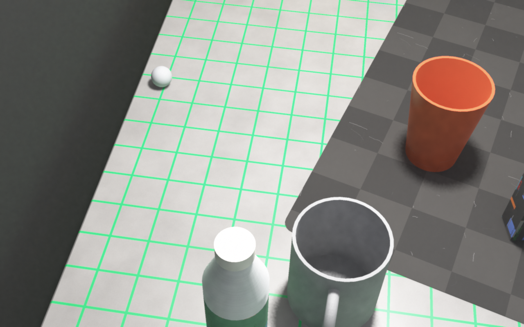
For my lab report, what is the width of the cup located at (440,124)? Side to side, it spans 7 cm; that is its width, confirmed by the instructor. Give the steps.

Physical size = 7.0 cm (as stated)
There's nothing to calculate: the width is 7.0 cm.
